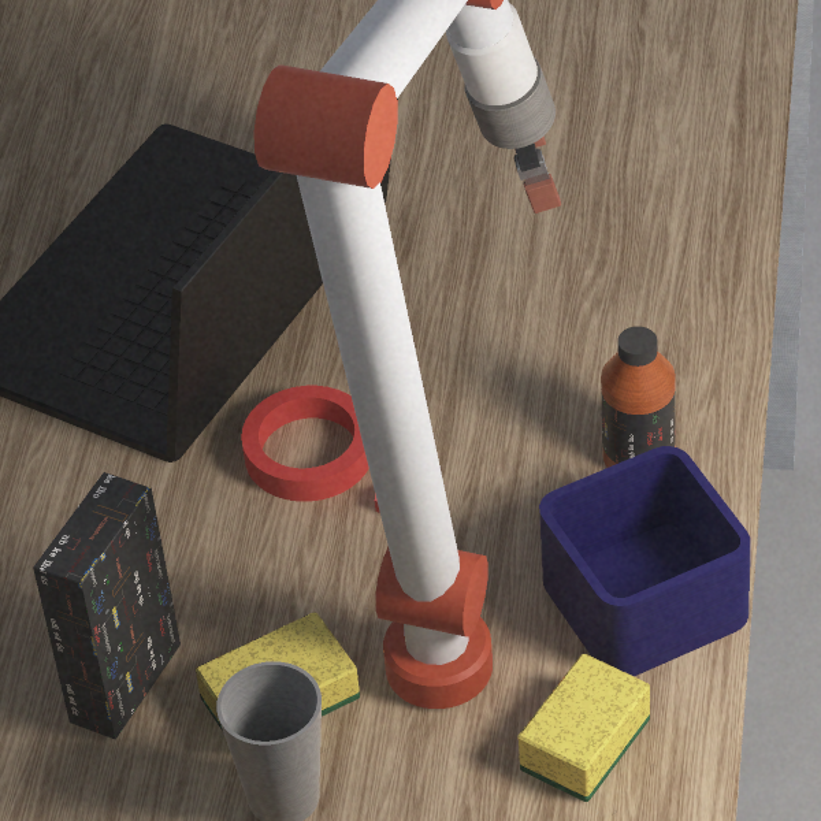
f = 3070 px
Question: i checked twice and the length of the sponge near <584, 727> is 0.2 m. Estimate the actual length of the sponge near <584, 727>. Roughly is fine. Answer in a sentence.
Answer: No need to estimate: it's 0.2 m.

